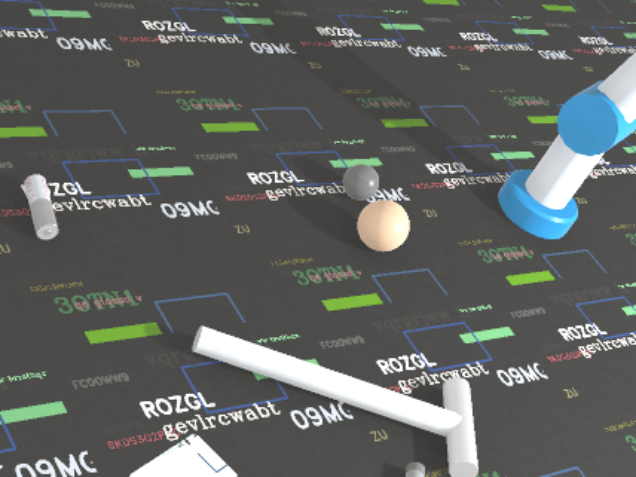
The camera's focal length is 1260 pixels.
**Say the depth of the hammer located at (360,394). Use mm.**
around 1182 mm

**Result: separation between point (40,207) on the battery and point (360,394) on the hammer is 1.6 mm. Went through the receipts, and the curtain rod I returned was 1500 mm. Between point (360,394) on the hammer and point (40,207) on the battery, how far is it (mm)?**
1.6 mm can't be right. It looks like about 349 mm.

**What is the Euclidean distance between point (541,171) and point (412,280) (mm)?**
around 262 mm

